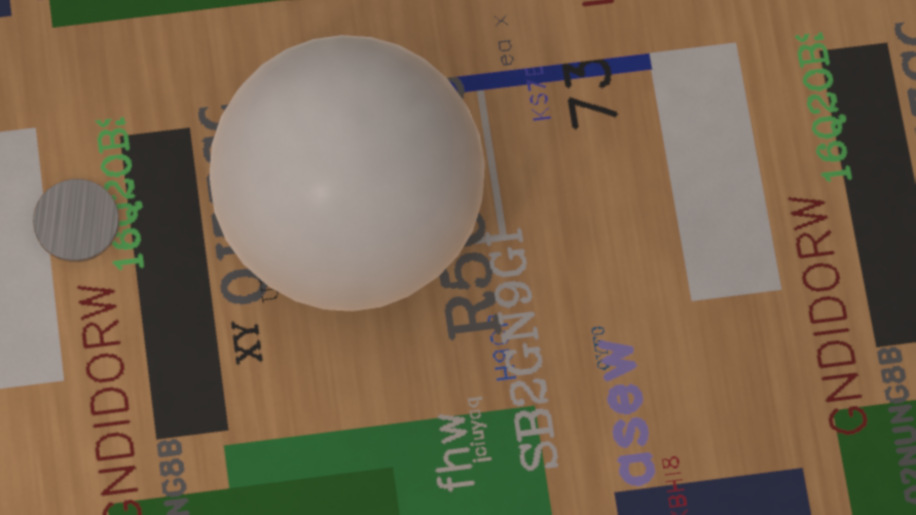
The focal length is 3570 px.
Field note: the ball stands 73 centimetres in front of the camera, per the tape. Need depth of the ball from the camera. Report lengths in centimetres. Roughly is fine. 73 centimetres
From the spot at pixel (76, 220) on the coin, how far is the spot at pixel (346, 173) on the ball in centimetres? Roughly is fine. 8 centimetres
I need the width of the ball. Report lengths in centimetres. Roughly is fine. 6 centimetres
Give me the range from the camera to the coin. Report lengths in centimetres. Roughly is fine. 78 centimetres
